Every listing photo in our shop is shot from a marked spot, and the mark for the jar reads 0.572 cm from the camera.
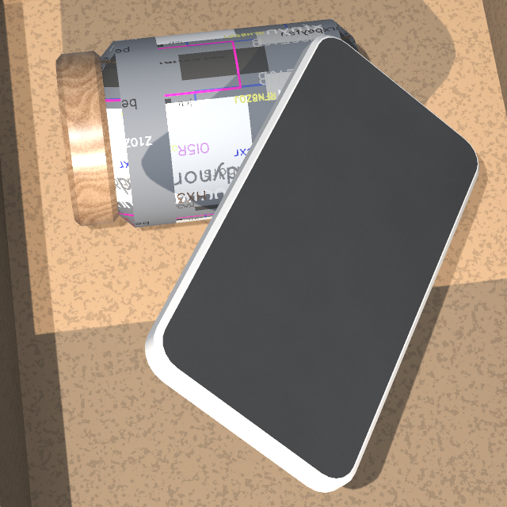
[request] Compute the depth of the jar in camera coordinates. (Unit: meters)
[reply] About 0.572 m, going by the photo. Is 0.572 cm a typo?
